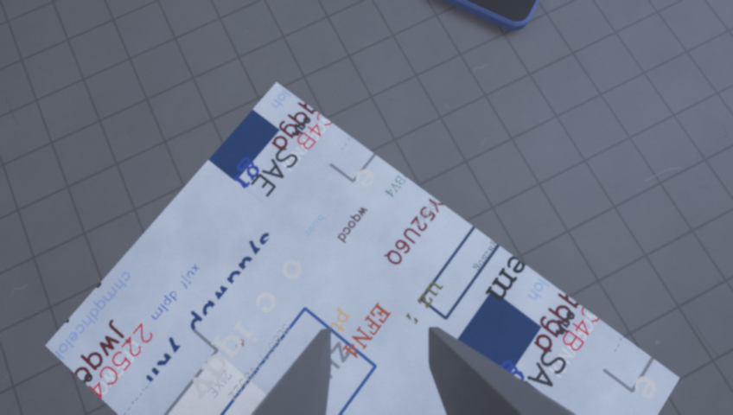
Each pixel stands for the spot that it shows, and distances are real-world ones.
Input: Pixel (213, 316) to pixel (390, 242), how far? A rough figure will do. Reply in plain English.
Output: Looks like 11 cm.
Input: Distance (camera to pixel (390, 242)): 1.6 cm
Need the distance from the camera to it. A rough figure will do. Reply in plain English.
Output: I think there's been a mix-up: it looks like 24 cm, not 1.6 cm.
